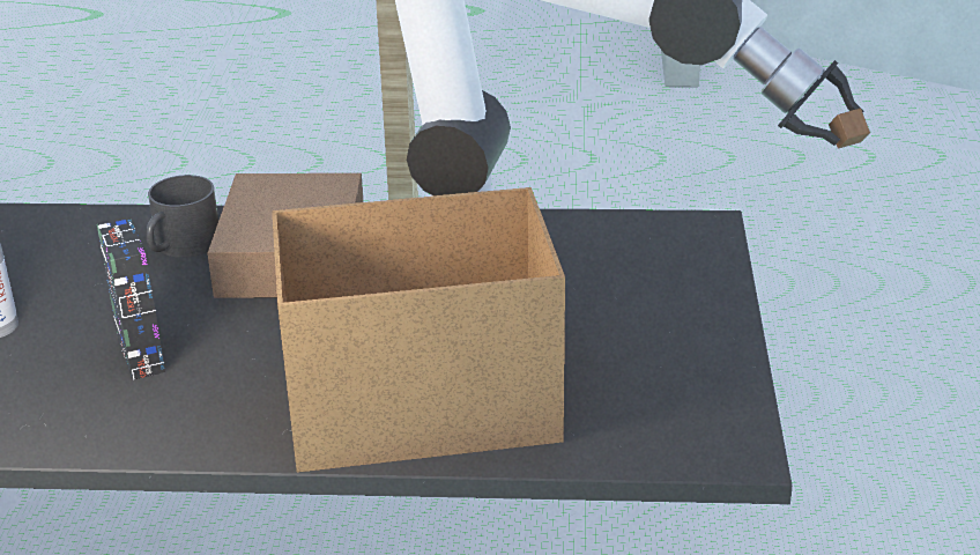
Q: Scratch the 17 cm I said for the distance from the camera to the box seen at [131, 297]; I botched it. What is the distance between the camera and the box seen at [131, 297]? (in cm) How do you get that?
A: Physical span ≈ 19.1 cm
Opposite edges: (117, 220), (146, 376)
Span in pixels = √((146 − 117)² + (376 − 220)²) = 159 px
Focal length ≈ 1470 px
Depth = focal length × physical span ÷ span in pixels = 1470 × 19.1 ÷ 159 = 176.6 cm
